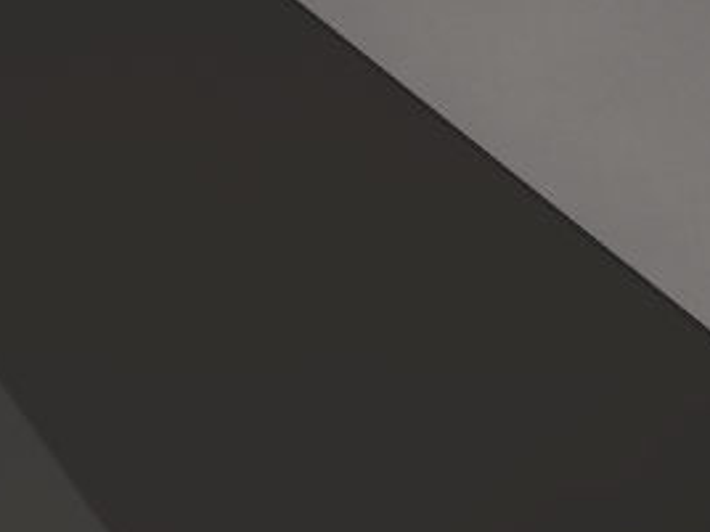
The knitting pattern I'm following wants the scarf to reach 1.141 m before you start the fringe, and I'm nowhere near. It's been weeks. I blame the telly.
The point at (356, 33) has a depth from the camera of 0.324 m.
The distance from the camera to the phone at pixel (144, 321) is 0.287 m.
